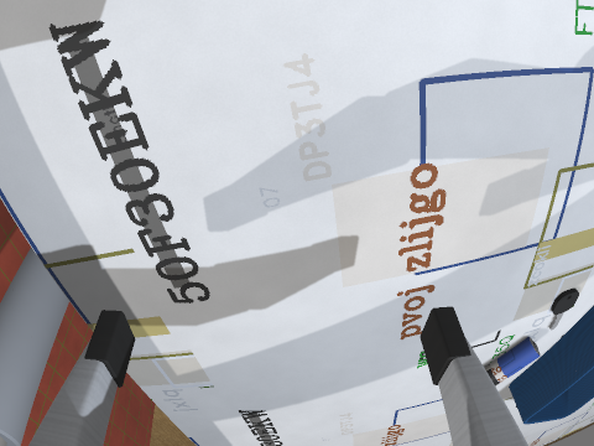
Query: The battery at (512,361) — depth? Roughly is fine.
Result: ~0.25 metres.
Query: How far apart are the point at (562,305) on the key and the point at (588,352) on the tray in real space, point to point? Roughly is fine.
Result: ~0.06 metres.
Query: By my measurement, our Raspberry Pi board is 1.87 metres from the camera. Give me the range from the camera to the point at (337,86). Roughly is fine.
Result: ~0.13 metres.
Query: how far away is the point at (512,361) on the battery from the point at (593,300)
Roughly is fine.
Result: ~0.08 metres.
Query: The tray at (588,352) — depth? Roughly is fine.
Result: ~0.24 metres.
